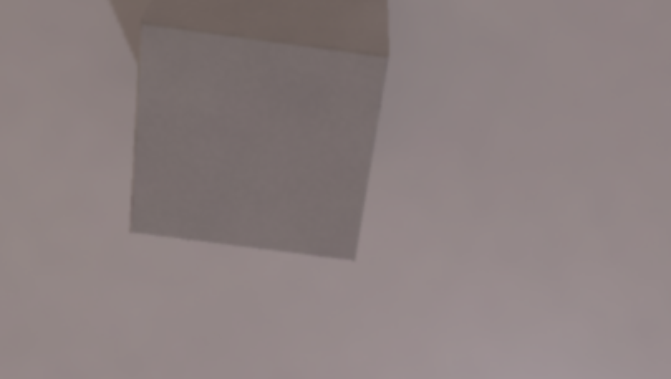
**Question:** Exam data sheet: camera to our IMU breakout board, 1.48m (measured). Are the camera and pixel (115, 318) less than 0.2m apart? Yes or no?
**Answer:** no

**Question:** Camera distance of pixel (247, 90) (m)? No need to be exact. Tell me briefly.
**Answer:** About 0.18m from the camera.

